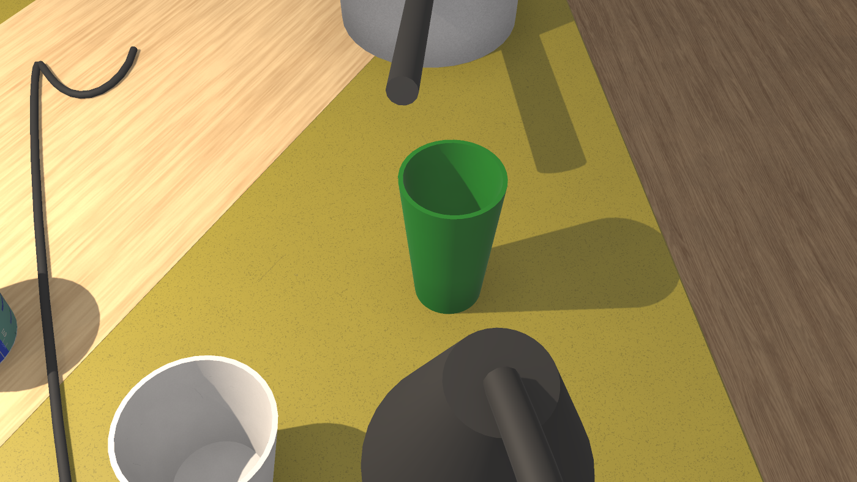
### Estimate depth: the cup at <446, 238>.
0.501 metres.

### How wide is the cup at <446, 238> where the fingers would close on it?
0.057 metres.

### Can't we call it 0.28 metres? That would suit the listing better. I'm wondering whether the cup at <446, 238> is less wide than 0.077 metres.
Yes.

